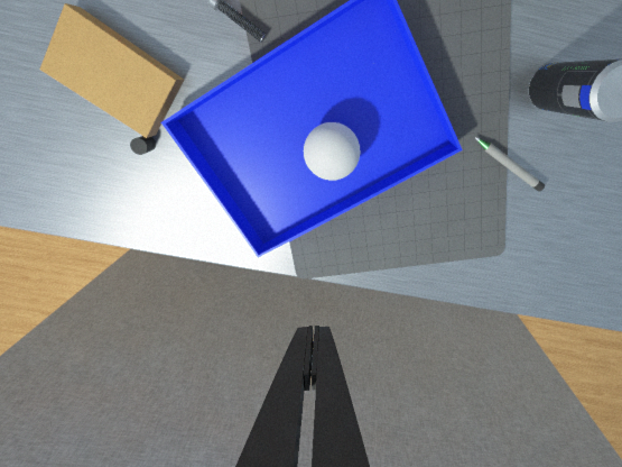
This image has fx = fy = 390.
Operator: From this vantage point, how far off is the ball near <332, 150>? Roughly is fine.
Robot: About 43 centimetres from the camera.
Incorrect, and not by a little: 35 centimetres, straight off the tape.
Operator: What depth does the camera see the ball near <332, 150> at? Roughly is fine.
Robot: The stated value is 35 centimetres.
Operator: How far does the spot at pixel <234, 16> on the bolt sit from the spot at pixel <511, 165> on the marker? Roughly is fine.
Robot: Straight line: 30 centimetres.
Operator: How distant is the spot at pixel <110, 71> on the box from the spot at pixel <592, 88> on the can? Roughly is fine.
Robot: It comes to 40 centimetres.
